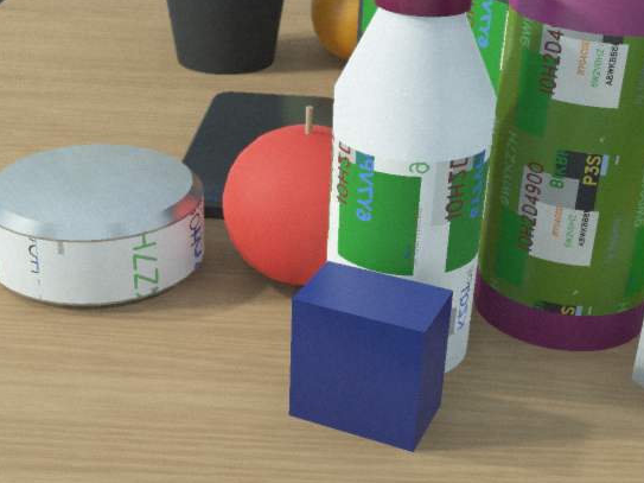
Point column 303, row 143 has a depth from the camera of 0.385m.
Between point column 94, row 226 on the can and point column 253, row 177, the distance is 0.06m.
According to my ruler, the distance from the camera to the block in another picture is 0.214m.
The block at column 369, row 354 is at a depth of 0.311m.
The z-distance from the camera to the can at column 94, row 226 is 0.372m.
